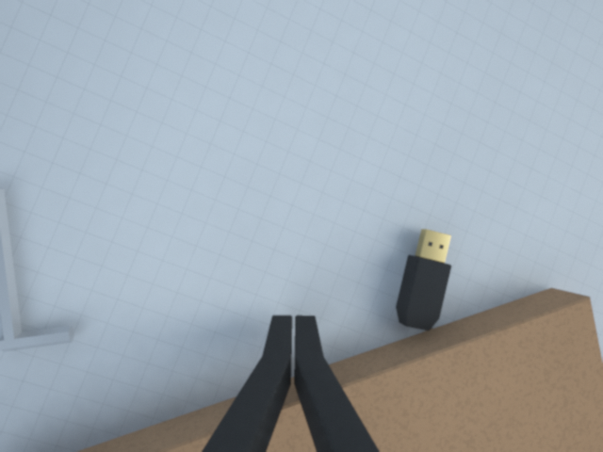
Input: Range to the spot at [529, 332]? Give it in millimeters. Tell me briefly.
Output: Close to 177 mm.
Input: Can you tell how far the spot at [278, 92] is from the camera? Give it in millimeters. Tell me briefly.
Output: About 174 mm from the camera.
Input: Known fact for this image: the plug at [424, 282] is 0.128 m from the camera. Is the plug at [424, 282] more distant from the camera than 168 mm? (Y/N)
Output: N.
